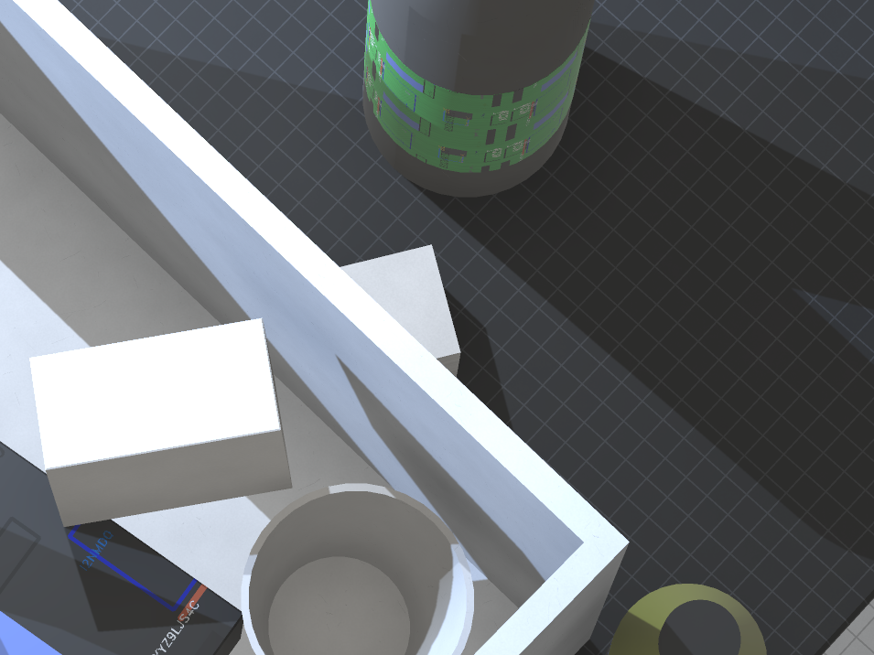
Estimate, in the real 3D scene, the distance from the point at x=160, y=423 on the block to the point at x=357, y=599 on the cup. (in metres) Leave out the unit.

0.16

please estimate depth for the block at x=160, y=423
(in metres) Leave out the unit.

1.73

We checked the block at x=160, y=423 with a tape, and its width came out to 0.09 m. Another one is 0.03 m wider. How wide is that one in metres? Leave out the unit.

0.12

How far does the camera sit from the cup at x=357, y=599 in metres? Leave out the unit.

1.84

